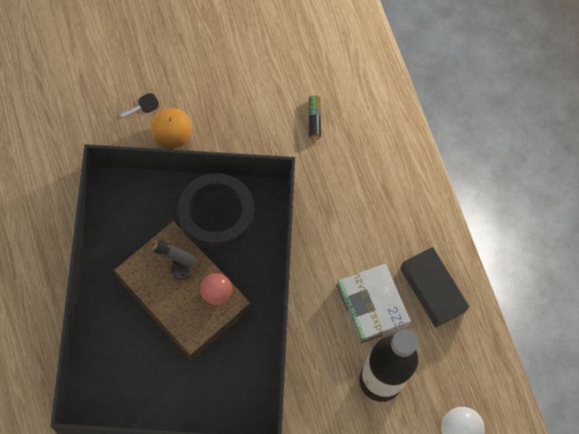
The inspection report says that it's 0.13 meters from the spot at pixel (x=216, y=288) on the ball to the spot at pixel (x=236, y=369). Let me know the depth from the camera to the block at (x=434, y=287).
Approx. 1.63 meters
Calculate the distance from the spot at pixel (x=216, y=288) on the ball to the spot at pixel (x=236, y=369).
0.13 meters
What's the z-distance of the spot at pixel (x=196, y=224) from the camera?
Approx. 1.68 meters
